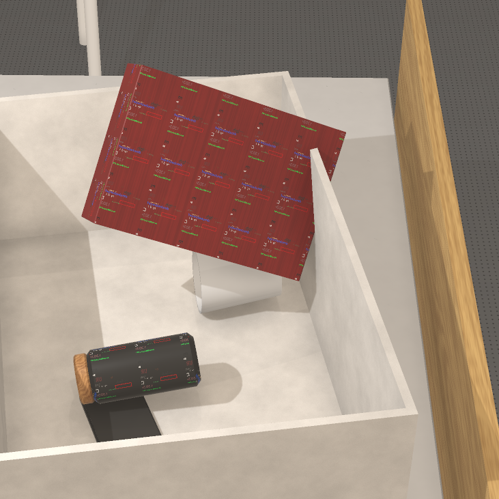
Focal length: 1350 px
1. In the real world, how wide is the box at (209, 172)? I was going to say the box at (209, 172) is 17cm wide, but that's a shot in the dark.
18cm
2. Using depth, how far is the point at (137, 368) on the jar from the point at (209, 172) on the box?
24cm
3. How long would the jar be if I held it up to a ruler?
14cm
